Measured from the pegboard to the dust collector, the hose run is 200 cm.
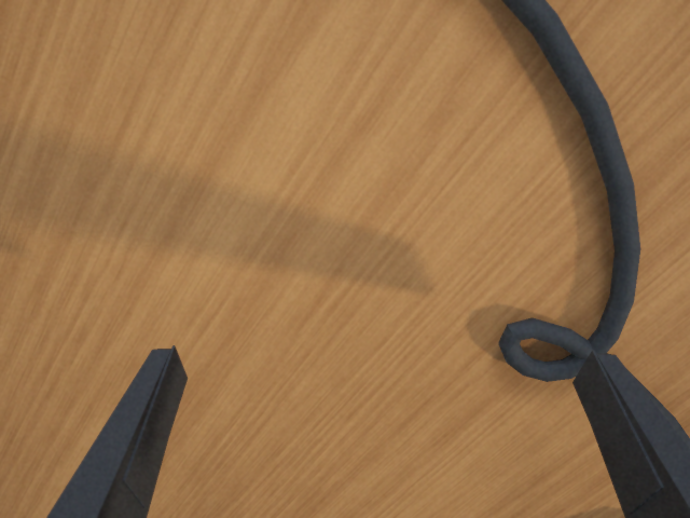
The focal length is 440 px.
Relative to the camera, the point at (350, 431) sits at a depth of 16.7 cm.
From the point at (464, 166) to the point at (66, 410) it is 17.7 cm.
